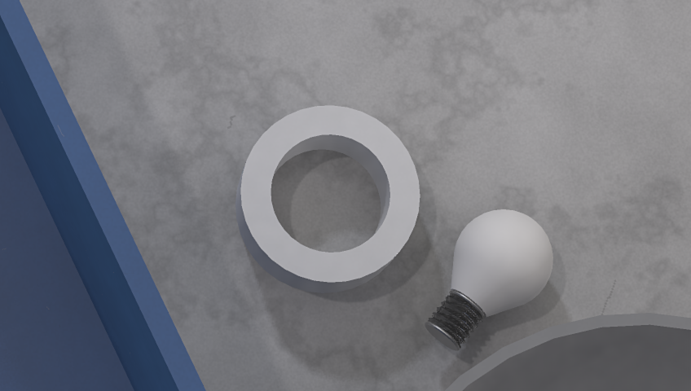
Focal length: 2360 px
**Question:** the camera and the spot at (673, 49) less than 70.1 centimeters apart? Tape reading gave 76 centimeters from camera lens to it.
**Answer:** No

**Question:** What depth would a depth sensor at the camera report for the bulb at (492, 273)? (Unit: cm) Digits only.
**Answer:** 71

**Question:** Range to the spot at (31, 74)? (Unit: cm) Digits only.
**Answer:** 59.4

